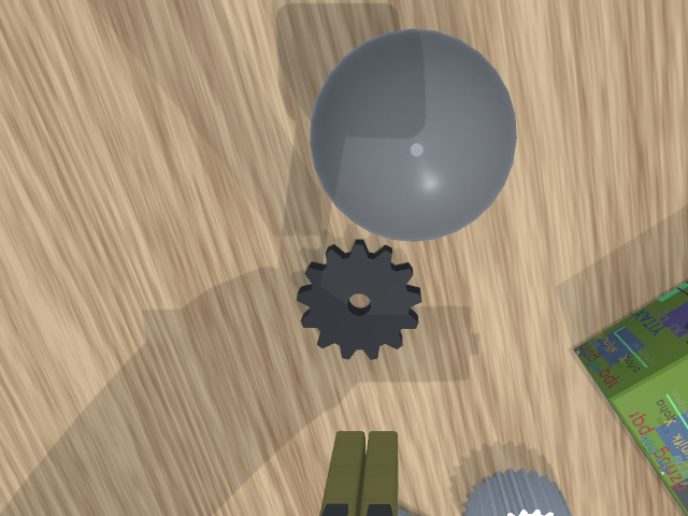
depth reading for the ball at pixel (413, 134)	4.5 inches
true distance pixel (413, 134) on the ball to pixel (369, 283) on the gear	2.9 inches
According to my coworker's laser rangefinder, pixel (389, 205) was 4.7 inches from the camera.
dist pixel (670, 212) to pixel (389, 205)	4.2 inches
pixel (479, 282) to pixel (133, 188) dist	4.8 inches
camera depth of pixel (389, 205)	4.7 inches
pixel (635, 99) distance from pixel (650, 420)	3.9 inches
